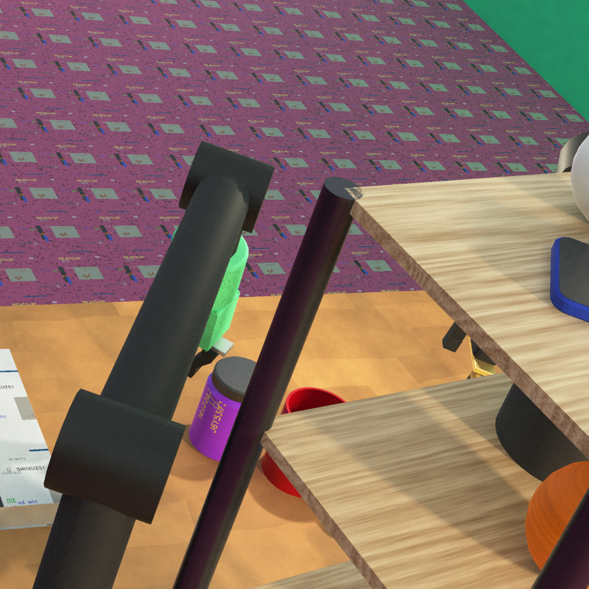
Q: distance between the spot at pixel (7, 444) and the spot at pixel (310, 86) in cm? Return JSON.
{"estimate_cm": 329.7}
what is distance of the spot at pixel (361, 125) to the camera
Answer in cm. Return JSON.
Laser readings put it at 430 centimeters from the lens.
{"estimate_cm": 430}
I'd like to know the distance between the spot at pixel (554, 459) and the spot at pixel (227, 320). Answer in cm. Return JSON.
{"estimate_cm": 56.3}
